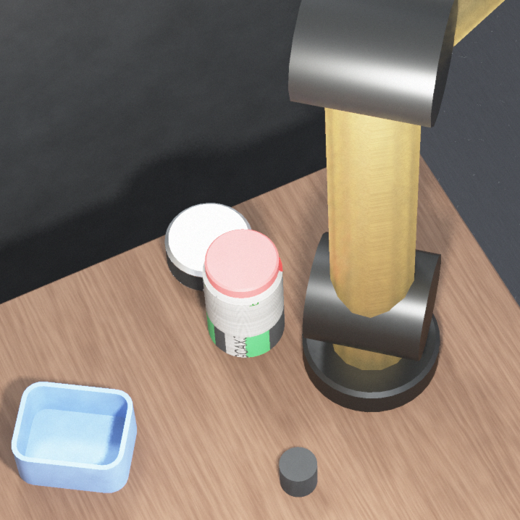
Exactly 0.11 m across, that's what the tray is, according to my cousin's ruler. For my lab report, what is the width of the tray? 0.11 m
